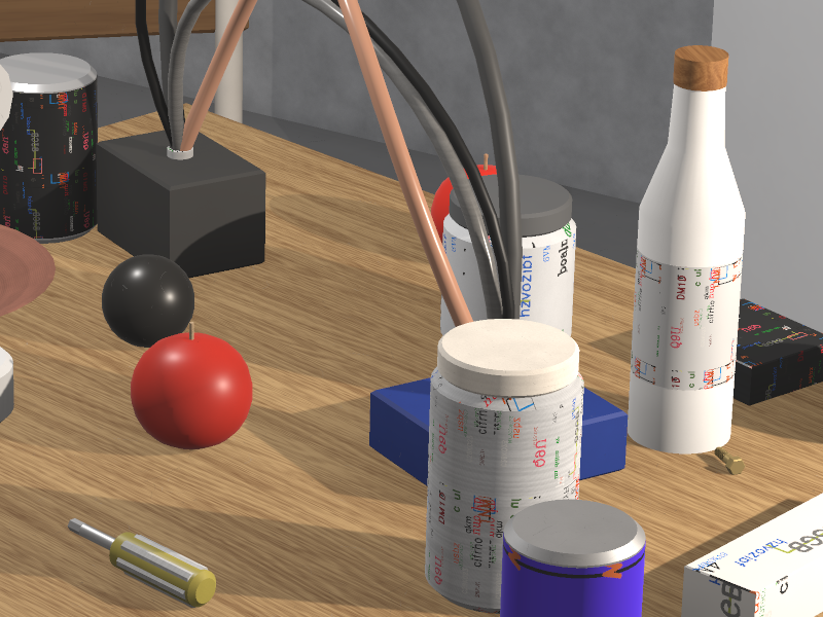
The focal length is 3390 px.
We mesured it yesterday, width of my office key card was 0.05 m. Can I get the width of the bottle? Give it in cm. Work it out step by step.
Distance from the camera ≈ 191.3 cm
Endpoints: (637, 246), (741, 252)
Size in pixels = √((741 − 637)² + (252 − 246)²) = 104 px
Real size = distance from the camera × size in pixels / focal length = 191.3 × 104 / 3390 = 5.9 cm
